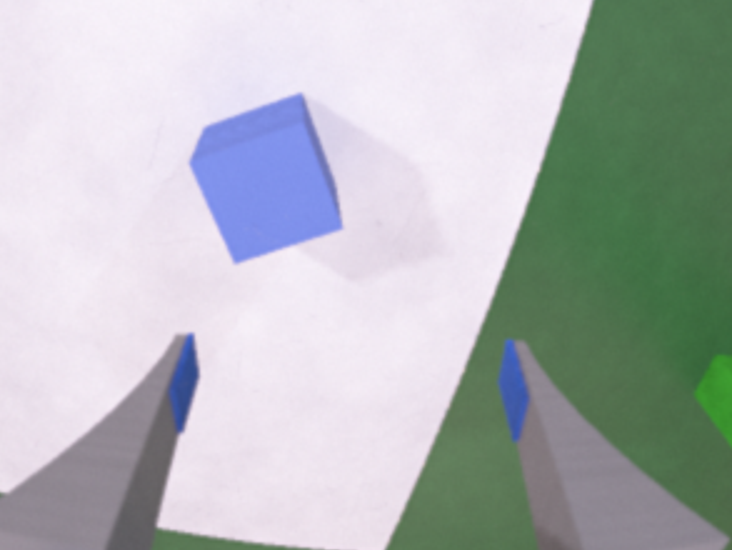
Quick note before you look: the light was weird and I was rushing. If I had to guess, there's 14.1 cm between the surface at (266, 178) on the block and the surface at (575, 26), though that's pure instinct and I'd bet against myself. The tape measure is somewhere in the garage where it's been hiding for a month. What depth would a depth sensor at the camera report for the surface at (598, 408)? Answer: Around 131.5 cm.
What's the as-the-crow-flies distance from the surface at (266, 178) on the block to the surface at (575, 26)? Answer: Around 14.9 cm.
